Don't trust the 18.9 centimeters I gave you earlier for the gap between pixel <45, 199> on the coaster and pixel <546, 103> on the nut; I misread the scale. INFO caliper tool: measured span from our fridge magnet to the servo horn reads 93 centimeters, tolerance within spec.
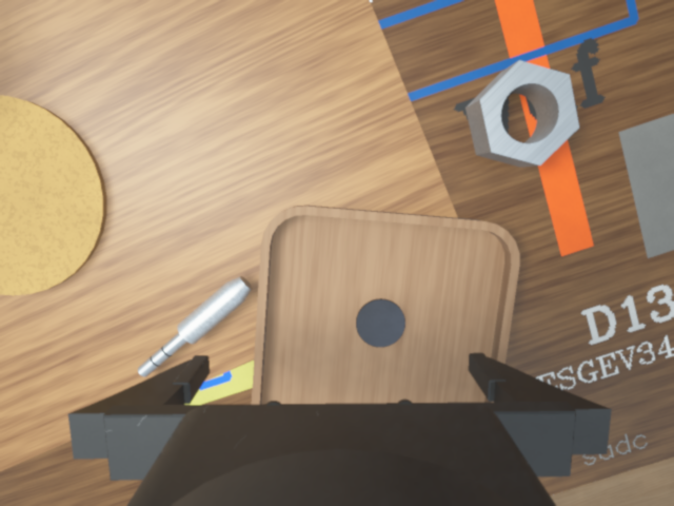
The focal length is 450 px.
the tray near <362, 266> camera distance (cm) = 21.4
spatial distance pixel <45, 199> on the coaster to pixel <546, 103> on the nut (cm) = 23
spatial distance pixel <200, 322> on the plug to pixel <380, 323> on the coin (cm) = 8.5
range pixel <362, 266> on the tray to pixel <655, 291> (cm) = 14.7
